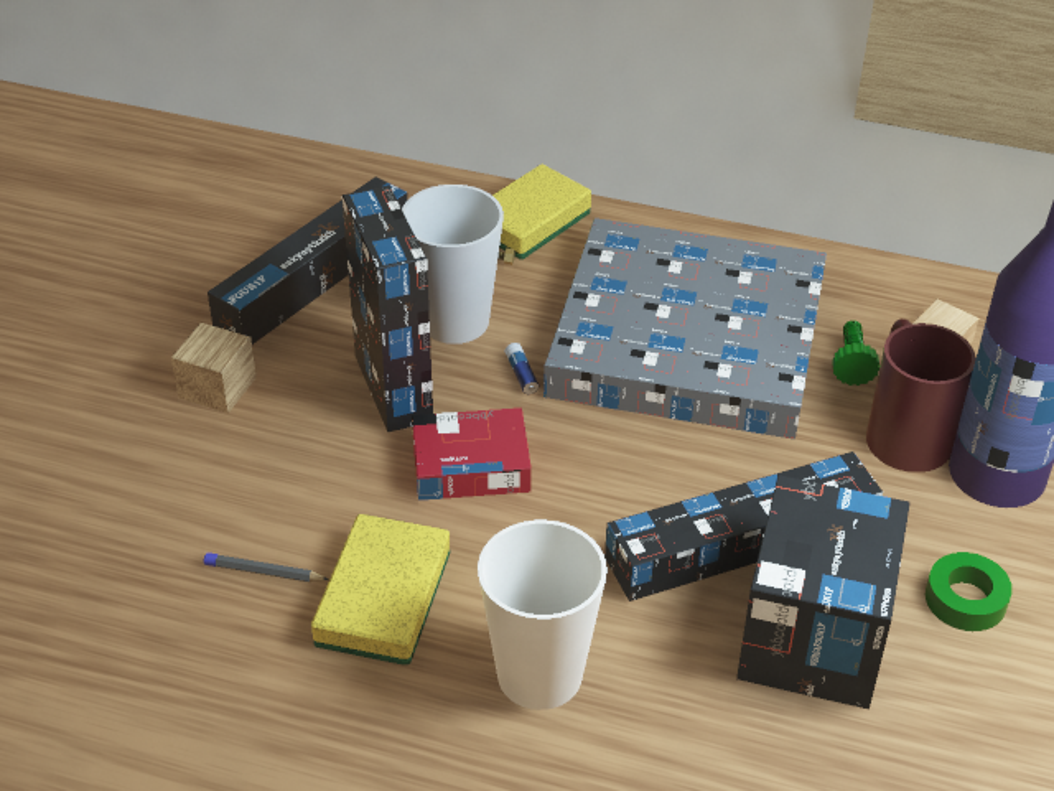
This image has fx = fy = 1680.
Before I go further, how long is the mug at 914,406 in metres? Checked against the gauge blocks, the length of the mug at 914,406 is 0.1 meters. 0.1 m
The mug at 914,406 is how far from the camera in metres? about 1.11 m
